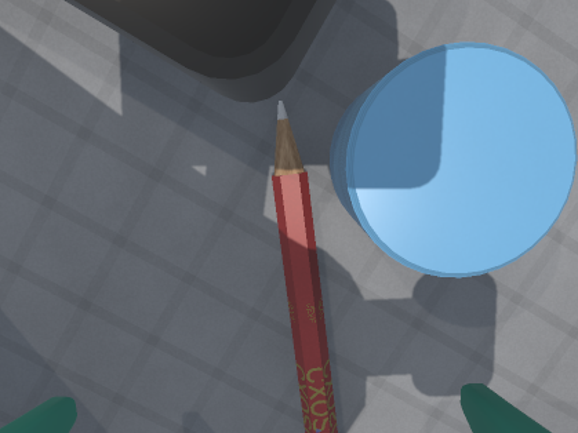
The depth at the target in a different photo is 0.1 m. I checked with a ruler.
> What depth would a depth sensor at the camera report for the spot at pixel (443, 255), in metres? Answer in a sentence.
The camera sees the spot at pixel (443, 255) at a depth of 0.091 m.
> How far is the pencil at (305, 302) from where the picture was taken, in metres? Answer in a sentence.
Measured from the camera, the pencil at (305, 302) is 0.125 m away.
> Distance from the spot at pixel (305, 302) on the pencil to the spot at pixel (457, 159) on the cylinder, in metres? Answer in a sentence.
A string stretched from the spot at pixel (457, 159) on the cylinder to the spot at pixel (305, 302) on the pencil would measure 0.062 m.
